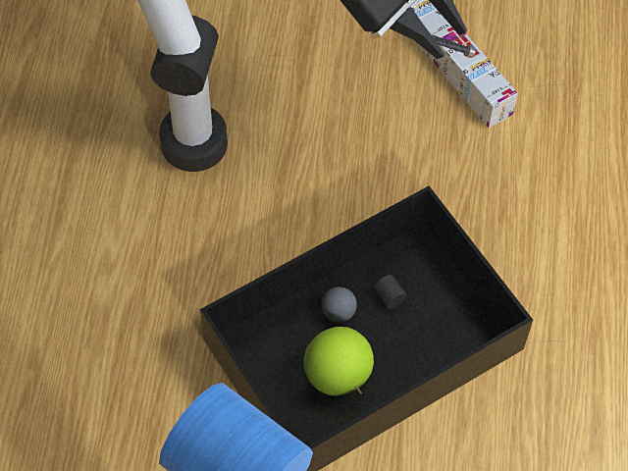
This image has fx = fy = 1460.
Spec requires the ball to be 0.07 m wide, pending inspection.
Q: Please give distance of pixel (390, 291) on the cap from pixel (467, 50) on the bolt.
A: 0.3 m
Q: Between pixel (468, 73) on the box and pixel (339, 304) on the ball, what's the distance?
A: 0.35 m
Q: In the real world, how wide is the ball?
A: 0.04 m
